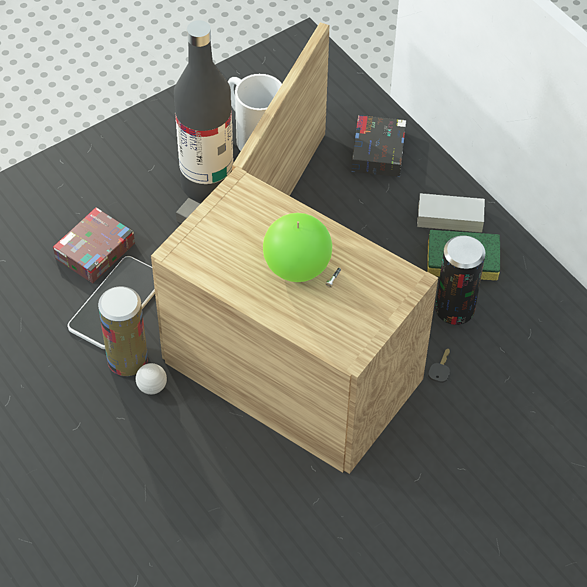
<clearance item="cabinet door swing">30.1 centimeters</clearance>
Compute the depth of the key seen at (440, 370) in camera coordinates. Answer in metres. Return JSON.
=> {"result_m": 1.97}
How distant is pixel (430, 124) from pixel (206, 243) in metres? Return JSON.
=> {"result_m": 0.89}
